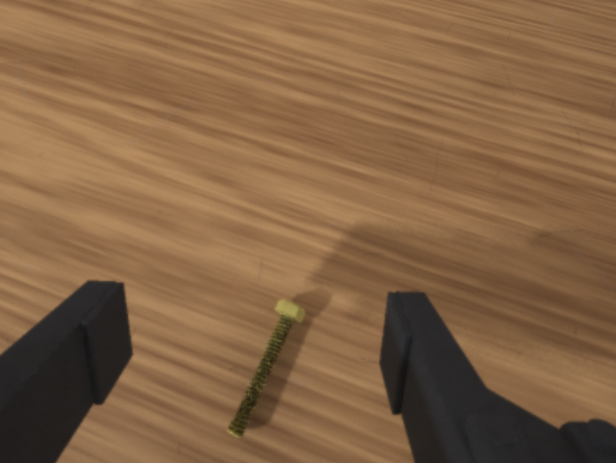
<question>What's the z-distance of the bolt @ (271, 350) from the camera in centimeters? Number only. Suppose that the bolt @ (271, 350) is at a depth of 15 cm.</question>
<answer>15</answer>
